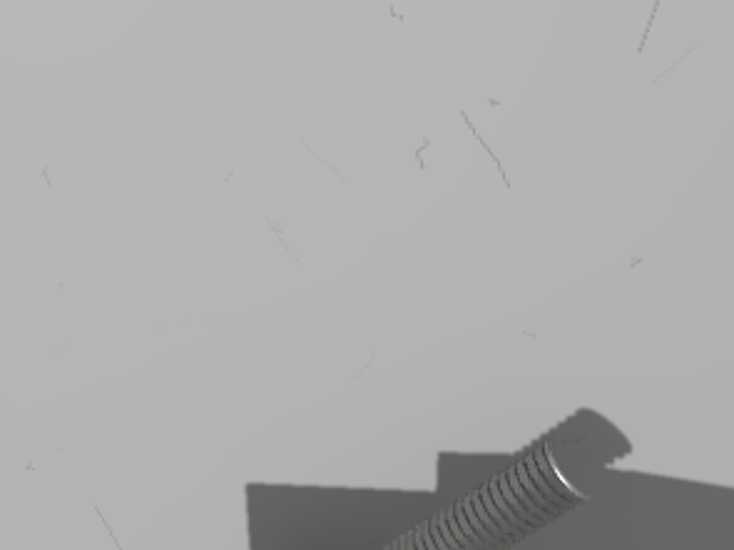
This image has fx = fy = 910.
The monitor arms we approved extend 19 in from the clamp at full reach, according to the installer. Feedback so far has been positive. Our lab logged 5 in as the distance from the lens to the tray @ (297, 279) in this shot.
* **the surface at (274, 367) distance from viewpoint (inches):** 5
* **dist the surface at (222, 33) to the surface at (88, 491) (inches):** 3
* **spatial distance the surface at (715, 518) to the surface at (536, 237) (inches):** 2
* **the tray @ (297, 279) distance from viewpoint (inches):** 5
